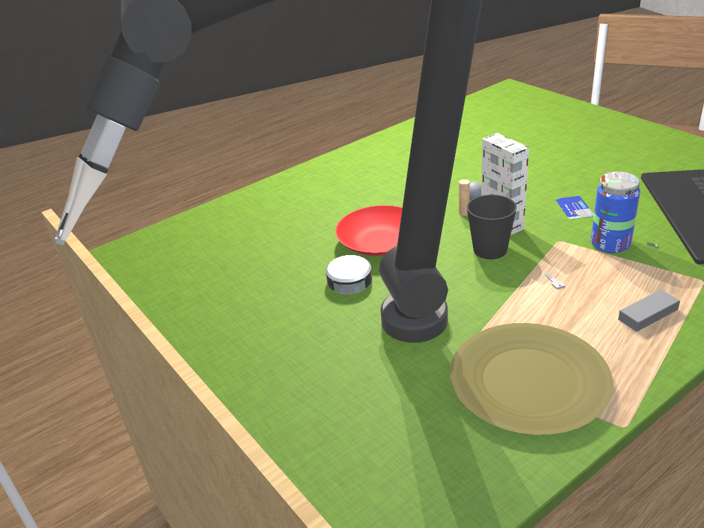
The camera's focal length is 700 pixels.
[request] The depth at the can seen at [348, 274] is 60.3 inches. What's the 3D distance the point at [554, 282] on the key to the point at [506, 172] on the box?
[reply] ~10.9 inches
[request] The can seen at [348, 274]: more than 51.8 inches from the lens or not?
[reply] Yes
